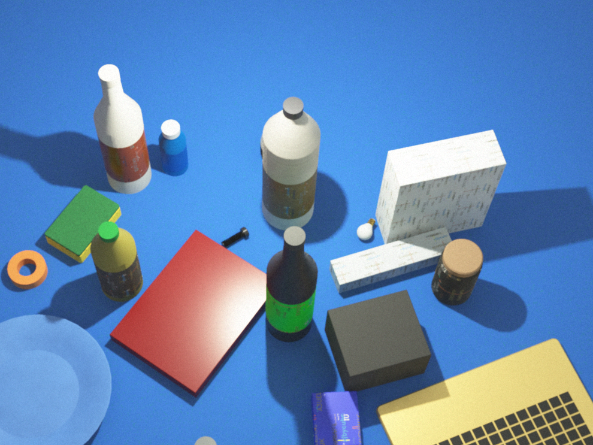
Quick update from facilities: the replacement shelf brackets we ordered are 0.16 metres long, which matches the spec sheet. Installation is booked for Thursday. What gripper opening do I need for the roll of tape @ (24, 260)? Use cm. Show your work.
Depth ~ 179.0 cm
Edge pixels: (10, 278), (44, 261)
Size in the image = sqrt((44 - 10)**2 + (278 - 261)**2) = 38 px
Focal length ~ 1090 px
Actual size = depth * size in the image / focal length = 179.0 * 38 / 1090 = 6.2 cm
